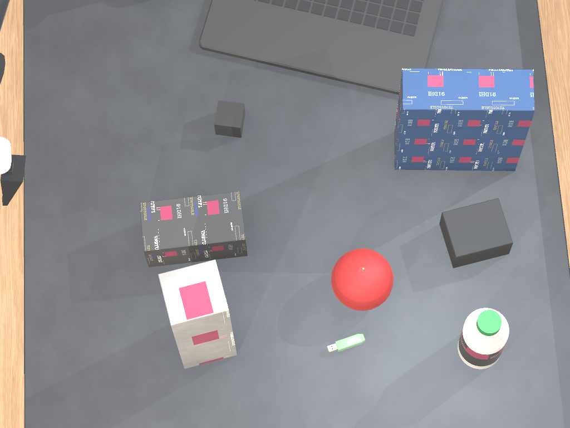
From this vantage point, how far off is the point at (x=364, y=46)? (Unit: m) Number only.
2.24
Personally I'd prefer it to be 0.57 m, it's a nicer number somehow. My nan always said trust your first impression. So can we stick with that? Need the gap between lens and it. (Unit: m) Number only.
2.24
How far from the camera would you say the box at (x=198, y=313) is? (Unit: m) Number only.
1.9
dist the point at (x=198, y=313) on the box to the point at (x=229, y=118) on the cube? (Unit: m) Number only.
0.37
